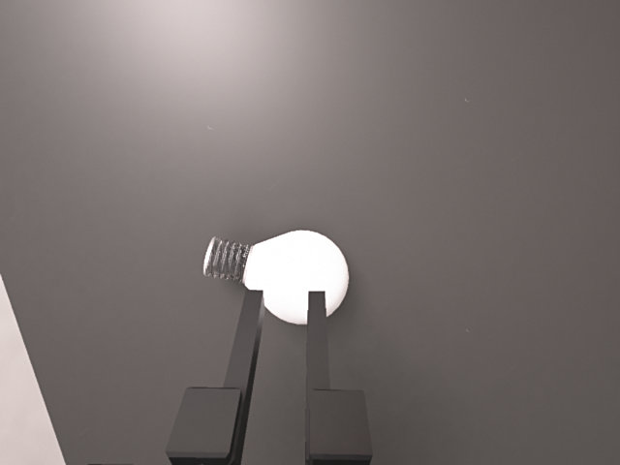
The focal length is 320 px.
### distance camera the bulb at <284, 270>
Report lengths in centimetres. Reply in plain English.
About 18.3 centimeters.

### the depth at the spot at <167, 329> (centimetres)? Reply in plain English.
24.3 centimeters.

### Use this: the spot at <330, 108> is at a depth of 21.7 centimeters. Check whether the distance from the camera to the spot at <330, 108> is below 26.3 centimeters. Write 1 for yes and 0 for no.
1

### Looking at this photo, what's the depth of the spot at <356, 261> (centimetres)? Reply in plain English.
It's 24.2 centimeters away.

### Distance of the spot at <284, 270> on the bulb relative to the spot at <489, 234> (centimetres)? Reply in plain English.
Straight line: 16.4 centimeters.

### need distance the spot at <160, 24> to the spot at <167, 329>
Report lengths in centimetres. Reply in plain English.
It comes to 20.7 centimeters.

